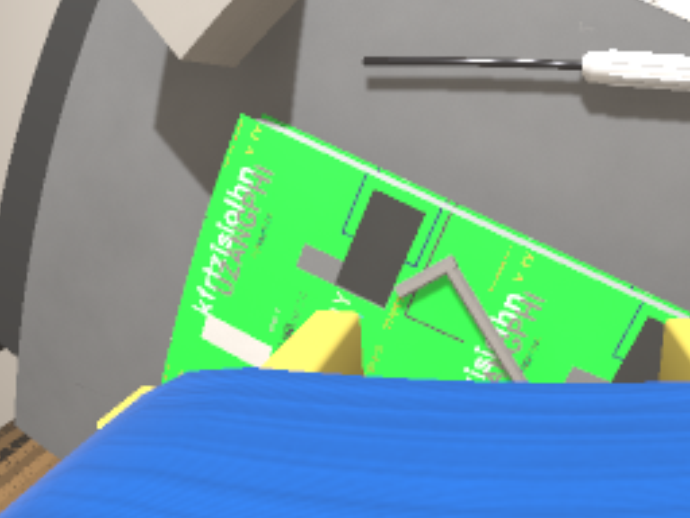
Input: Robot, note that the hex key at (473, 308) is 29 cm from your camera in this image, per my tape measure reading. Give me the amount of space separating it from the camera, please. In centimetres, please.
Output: 29
